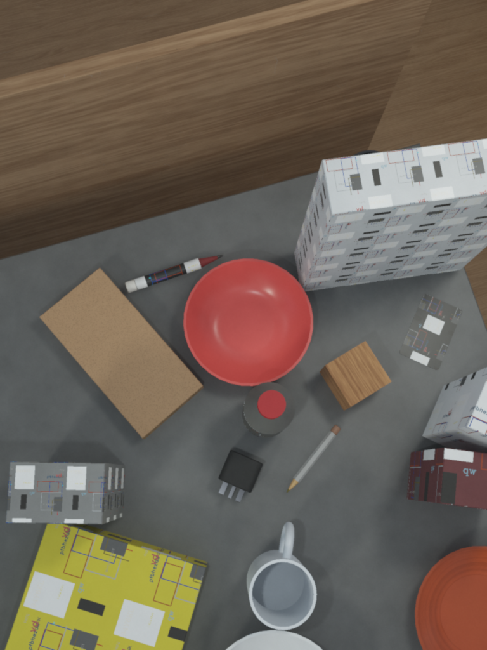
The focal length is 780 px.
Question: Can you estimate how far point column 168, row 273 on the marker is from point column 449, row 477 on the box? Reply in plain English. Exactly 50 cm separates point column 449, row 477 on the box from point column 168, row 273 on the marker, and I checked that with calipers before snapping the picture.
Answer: From point column 449, row 477 on the box to point column 168, row 273 on the marker it is 50 cm.

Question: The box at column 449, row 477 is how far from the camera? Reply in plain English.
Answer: The distance from the camera to the box at column 449, row 477 is 96.5 cm.

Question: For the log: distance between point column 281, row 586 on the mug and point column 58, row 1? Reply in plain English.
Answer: In the real scene, point column 281, row 586 on the mug and point column 58, row 1 are separated by 166.3 cm, point to point.

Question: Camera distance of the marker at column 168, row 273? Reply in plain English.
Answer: The depth of the marker at column 168, row 273 is 117.8 cm.

